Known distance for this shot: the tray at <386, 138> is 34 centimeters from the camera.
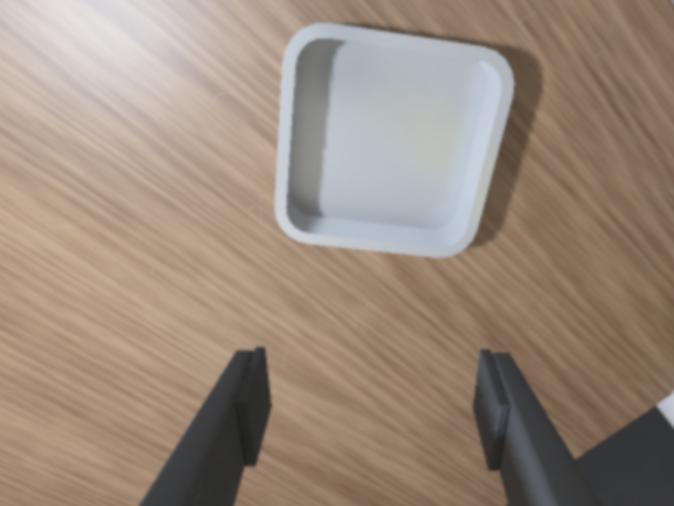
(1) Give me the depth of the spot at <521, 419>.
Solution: About 7.6 centimeters.
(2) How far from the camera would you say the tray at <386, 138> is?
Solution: 34 centimeters.
